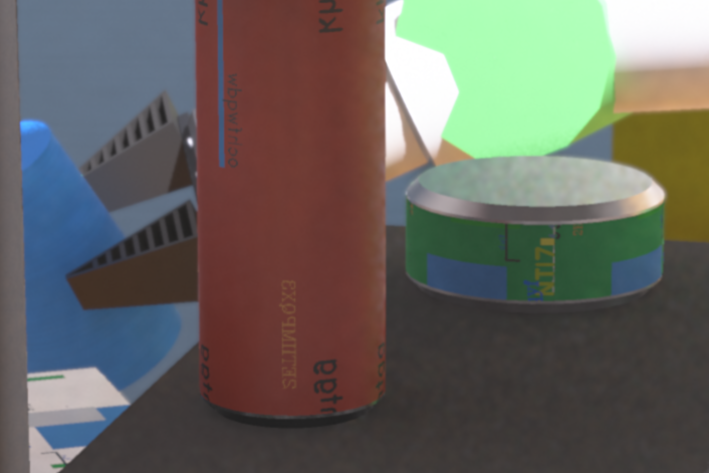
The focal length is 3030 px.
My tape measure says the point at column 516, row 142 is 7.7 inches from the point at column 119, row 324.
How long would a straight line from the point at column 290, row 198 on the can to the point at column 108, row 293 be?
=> I get 19.4 inches.
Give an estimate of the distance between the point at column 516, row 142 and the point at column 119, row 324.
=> You said it's 7.7 inches.
